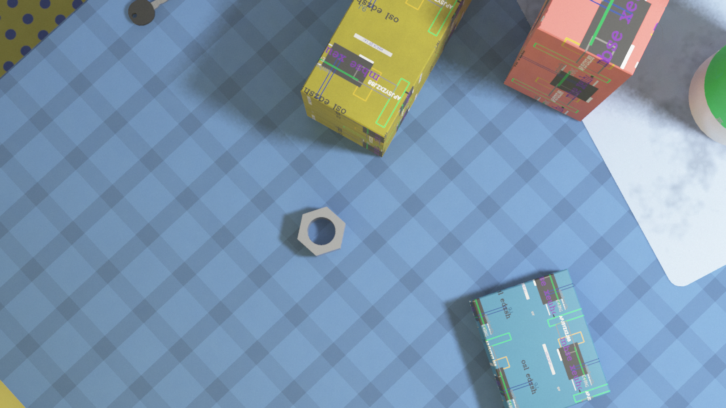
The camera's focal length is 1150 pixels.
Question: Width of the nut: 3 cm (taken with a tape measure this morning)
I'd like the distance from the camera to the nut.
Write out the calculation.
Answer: True size = 3.0 cm (your figure)
Endpoints: (300, 227), (342, 236)
Size in the image = √((342 − 300)² + (236 − 227)²) = 43 px
Depth = focal length × true size / size in the image = 1150 × 3.0 / 43 = 80.2 cm
